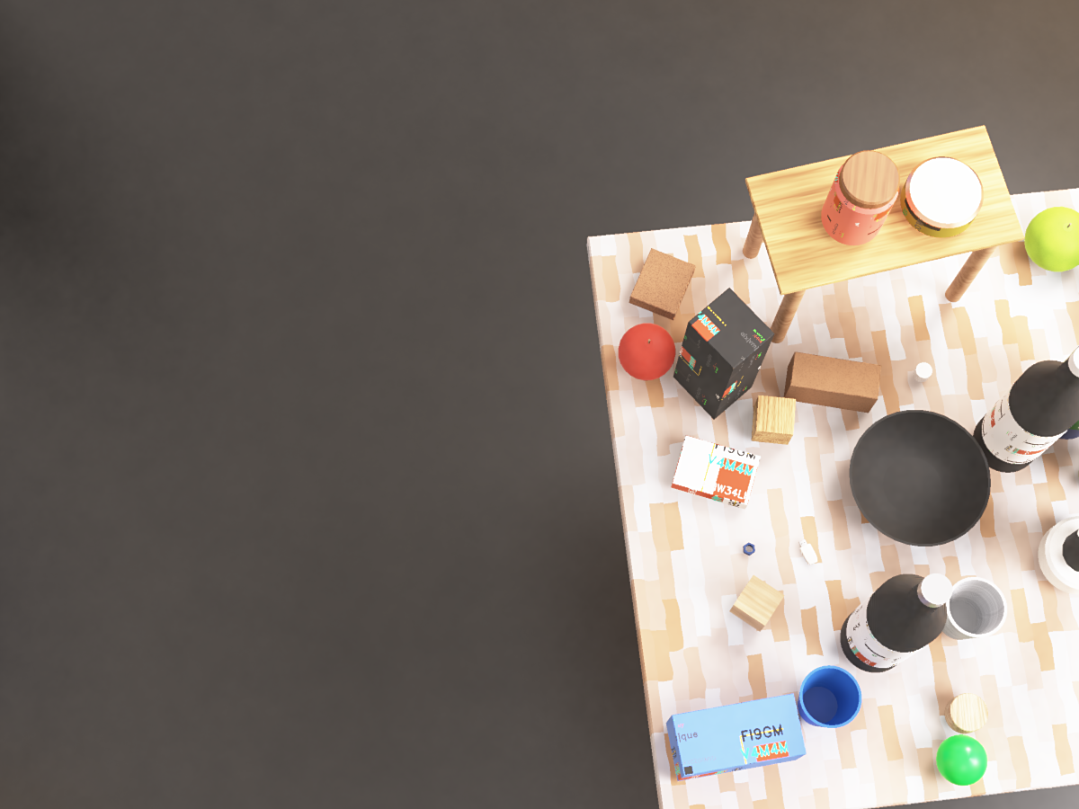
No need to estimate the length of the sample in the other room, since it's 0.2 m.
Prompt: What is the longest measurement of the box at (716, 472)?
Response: 0.09 m, roughly.

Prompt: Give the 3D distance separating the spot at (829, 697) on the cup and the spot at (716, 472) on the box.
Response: 0.28 m

